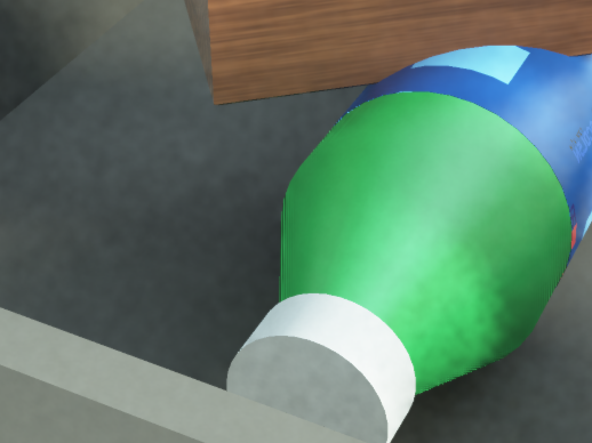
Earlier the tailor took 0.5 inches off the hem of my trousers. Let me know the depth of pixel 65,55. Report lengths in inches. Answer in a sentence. In camera coordinates, pixel 65,55 has a depth of 16.3 inches.
